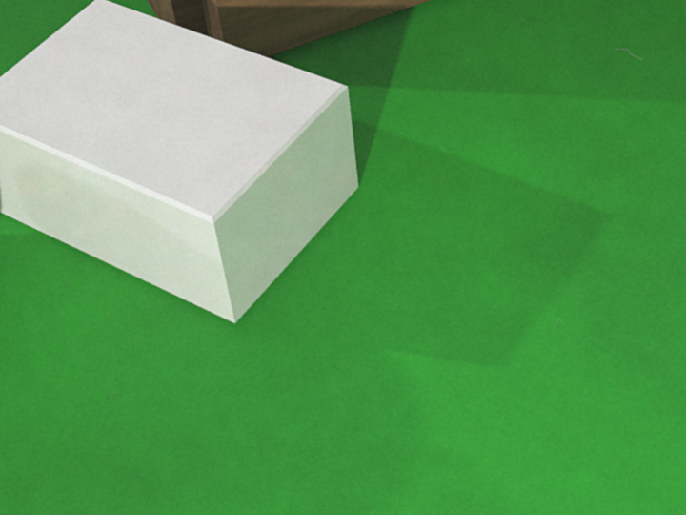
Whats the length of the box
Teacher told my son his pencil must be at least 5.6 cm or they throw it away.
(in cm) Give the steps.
Depth ≈ 30.2 cm
Endpoints: (8, 70), (326, 221)
Size in pixels = √((326 − 8)² + (221 − 70)²) = 352 px
Focal length ≈ 1370 px
True size = depth × size in pixels ÷ focal length = 30.2 × 352 ÷ 1370 = 7.8 cm
